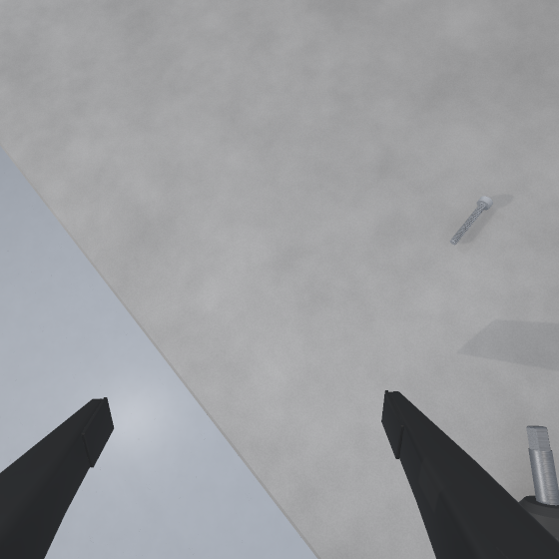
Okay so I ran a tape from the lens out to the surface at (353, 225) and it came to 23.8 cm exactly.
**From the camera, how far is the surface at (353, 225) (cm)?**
23.8

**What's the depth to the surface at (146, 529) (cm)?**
107.8

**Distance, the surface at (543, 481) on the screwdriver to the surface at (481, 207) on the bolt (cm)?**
15

